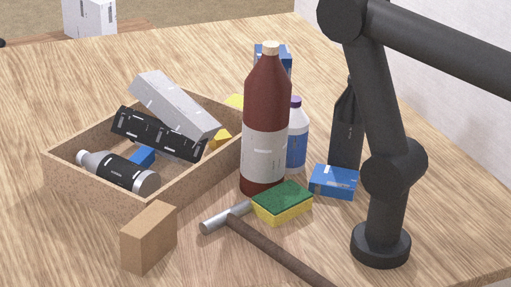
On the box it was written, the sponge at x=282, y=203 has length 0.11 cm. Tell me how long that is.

It looks closer to 0.11 metres, so I'd double-check that 0.11 cm.

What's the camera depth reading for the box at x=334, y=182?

1.5 metres

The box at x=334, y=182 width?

0.09 metres

